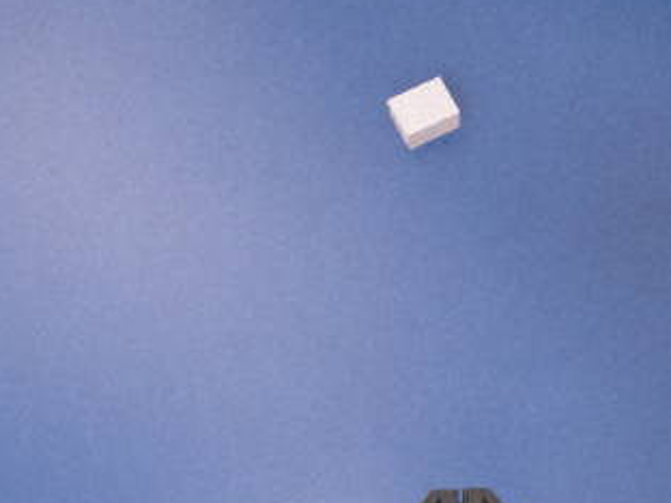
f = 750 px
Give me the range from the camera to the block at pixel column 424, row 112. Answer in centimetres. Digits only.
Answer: 40.1
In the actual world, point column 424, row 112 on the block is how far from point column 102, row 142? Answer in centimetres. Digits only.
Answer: 20.1
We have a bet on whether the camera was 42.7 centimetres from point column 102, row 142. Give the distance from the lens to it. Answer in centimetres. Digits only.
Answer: 45.3
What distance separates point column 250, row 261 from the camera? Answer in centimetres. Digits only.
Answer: 41.9
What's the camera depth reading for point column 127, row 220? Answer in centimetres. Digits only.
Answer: 43.8
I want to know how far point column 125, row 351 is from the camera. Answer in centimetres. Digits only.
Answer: 41.9
